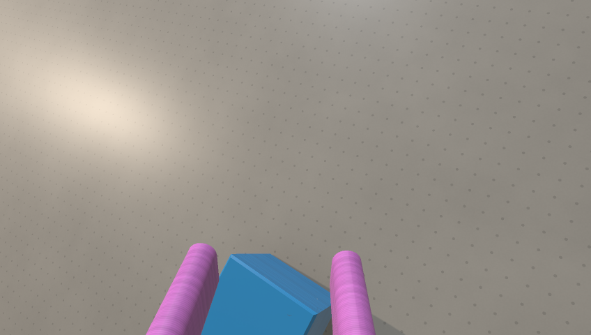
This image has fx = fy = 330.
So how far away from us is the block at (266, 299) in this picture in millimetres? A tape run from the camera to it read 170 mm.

170 mm

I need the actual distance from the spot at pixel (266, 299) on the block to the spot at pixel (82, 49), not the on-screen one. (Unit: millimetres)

roughly 348 mm

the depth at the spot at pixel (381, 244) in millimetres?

roughly 212 mm

